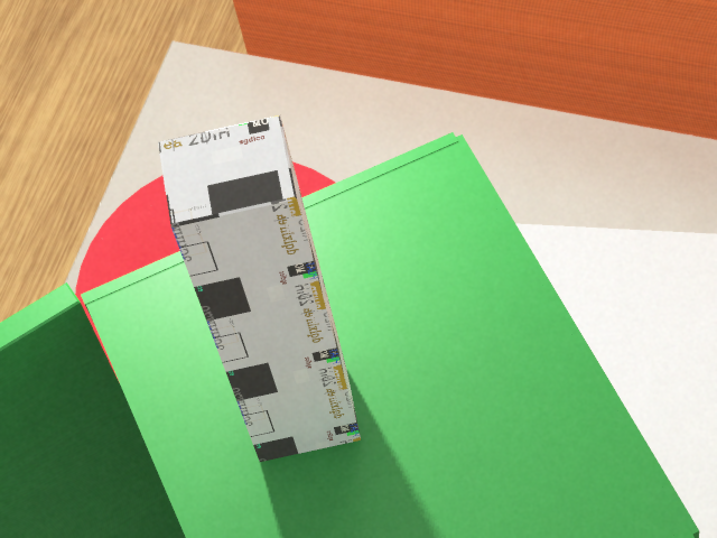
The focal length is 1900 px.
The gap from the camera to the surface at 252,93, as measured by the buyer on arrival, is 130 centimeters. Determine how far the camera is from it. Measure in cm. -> 130 centimeters
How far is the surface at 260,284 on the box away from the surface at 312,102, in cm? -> around 60.8 centimeters
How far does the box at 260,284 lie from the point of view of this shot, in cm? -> around 69.3 centimeters
